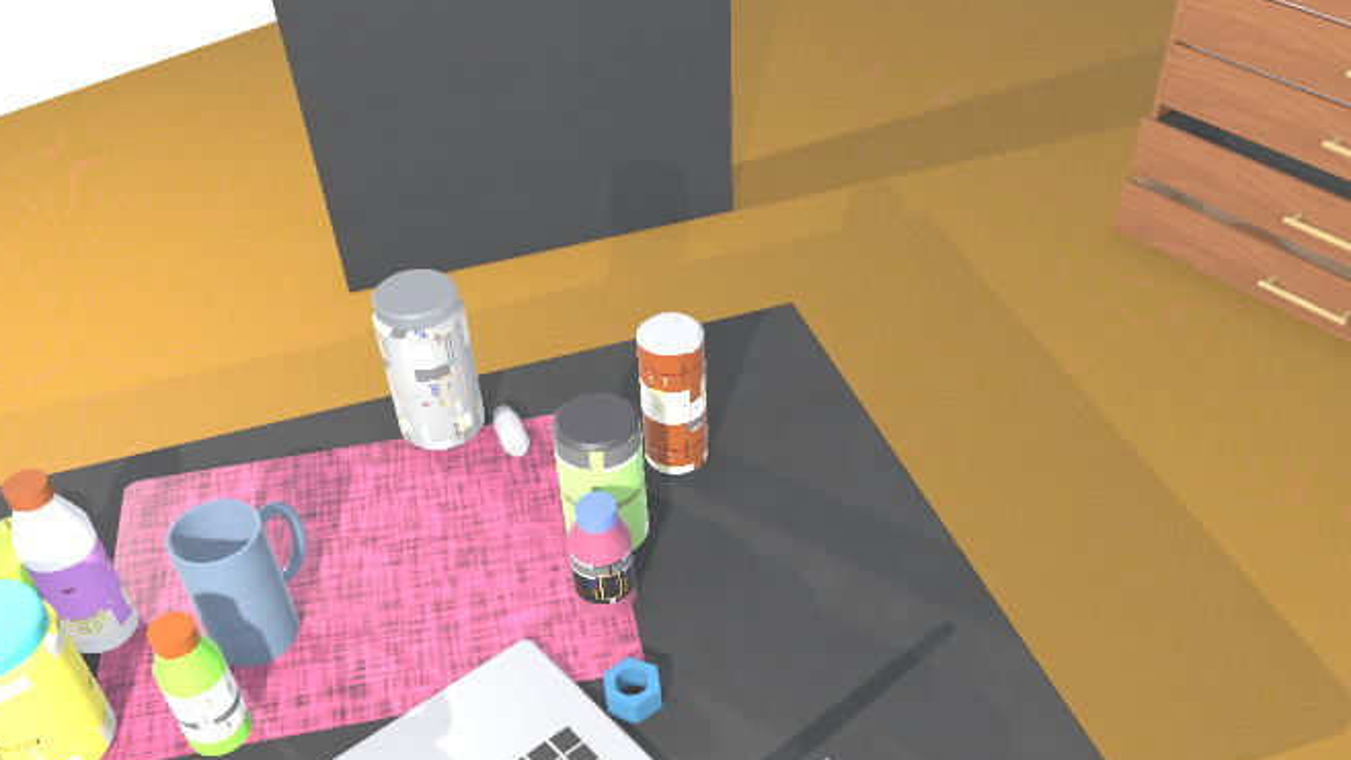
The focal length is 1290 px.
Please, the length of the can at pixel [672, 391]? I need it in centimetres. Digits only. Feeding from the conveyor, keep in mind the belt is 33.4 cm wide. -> 13.7
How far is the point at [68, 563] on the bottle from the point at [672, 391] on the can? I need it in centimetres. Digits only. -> 45.8
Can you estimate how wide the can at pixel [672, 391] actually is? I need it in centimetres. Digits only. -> 5.1
